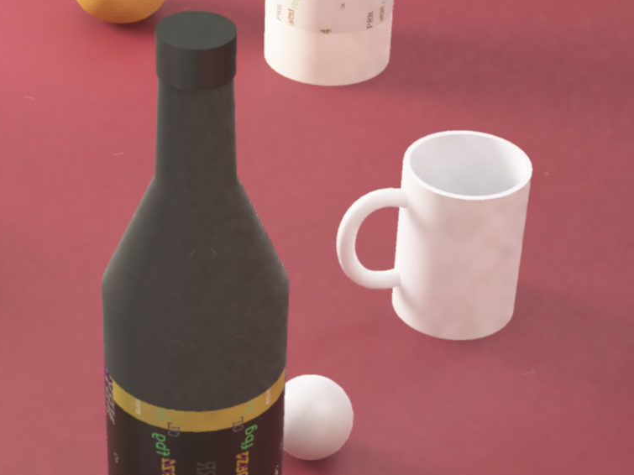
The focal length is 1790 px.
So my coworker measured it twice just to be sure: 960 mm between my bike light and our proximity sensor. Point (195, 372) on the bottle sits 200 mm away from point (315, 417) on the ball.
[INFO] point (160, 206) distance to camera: 694 mm
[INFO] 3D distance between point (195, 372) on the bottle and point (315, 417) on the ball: 200 mm
